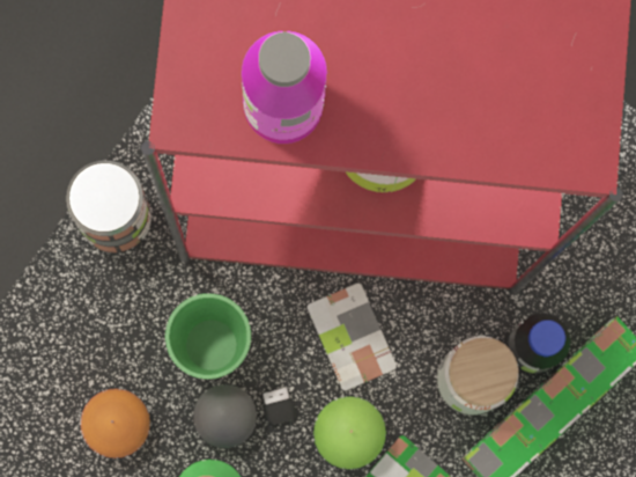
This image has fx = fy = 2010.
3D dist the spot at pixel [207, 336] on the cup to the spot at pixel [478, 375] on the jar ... 0.3 m
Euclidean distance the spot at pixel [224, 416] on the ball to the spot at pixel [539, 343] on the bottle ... 0.3 m
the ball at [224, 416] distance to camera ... 1.8 m
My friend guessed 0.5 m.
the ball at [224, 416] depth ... 1.8 m
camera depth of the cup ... 1.8 m
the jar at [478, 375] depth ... 1.7 m
